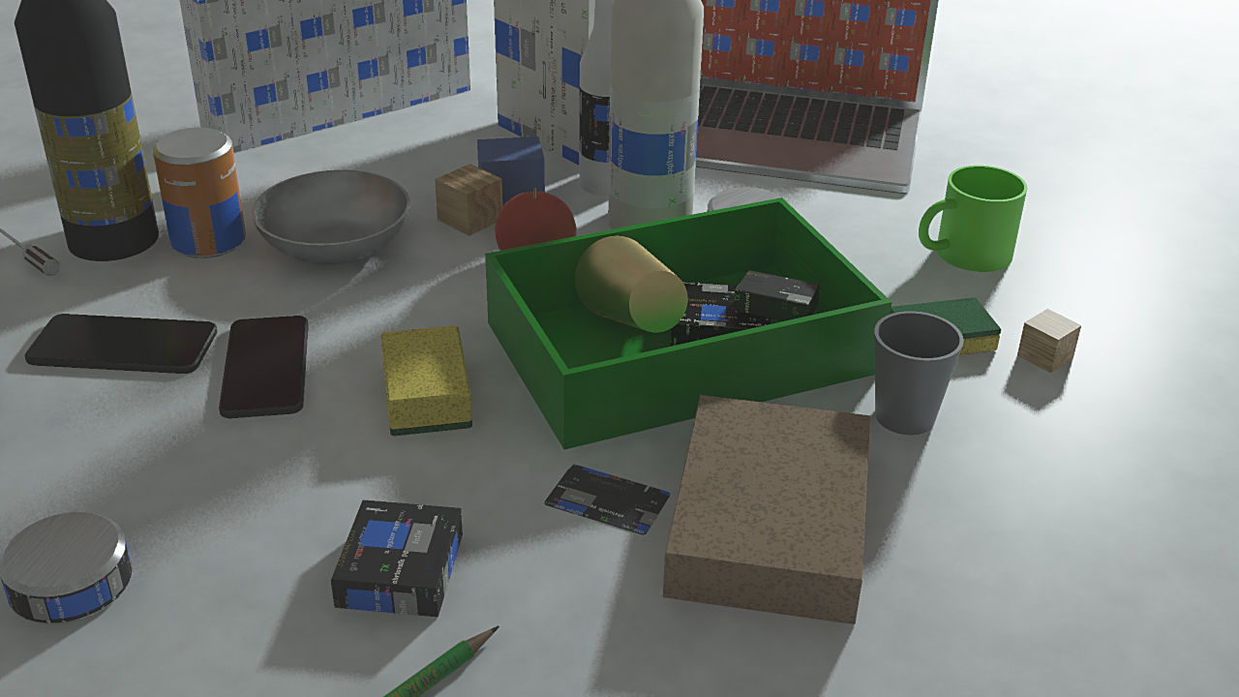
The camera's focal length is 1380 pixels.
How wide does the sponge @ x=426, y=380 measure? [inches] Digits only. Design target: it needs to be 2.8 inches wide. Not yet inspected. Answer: 2.7
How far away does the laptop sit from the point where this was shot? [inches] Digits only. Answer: 65.9
